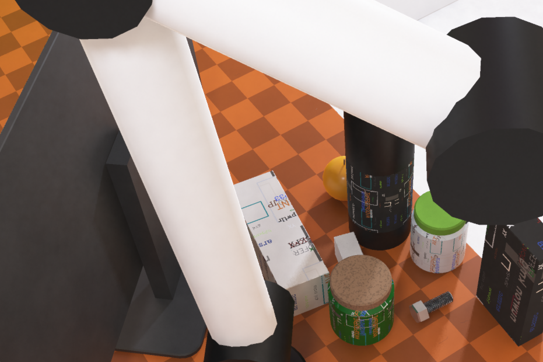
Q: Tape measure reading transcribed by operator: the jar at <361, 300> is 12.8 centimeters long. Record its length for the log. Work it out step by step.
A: True span = 12.8 cm, as given
There's nothing to calculate: the length is 12.8 cm.
